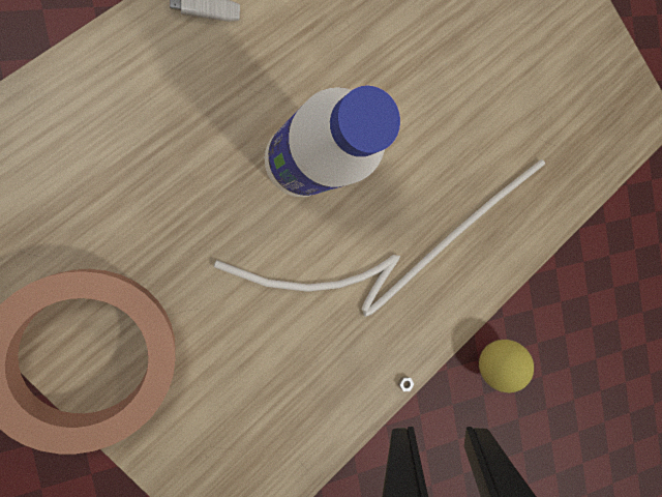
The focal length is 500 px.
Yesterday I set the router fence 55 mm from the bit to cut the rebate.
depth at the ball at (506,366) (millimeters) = 364
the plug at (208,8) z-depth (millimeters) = 323
